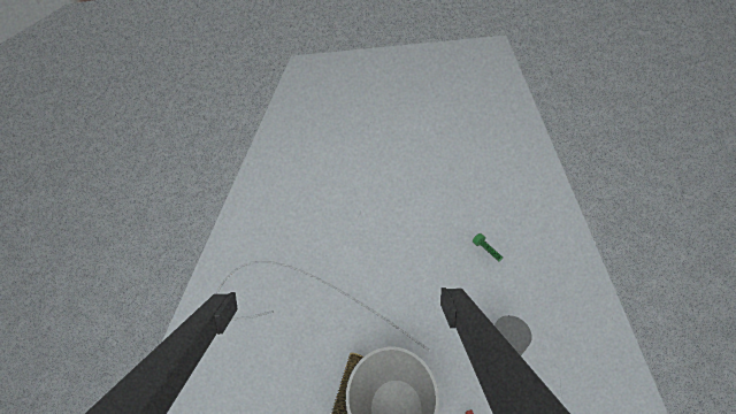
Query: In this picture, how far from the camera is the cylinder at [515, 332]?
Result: approx. 34 cm
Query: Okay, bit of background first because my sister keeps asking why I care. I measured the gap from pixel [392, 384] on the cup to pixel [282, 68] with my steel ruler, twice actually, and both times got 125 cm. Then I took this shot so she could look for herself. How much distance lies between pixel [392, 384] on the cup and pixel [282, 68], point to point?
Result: 125 cm
